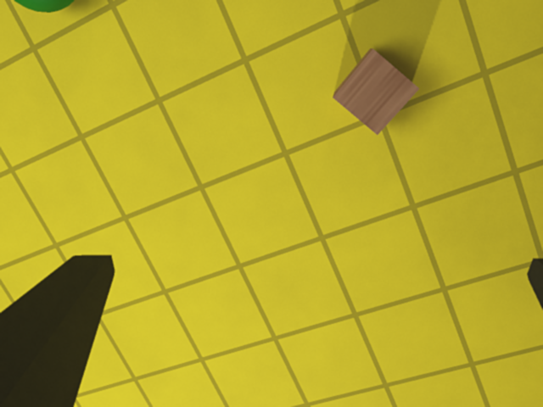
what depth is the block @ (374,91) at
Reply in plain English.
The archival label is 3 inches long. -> That's 9 inches.
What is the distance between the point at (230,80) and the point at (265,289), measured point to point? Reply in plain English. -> Roughly 5 inches.
